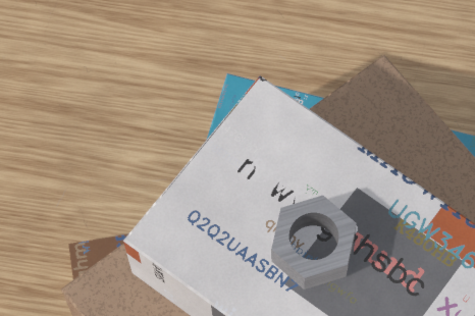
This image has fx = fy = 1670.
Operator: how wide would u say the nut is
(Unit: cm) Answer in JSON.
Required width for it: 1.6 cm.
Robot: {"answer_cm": 2.6}
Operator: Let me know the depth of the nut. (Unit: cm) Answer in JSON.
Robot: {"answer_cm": 55.8}
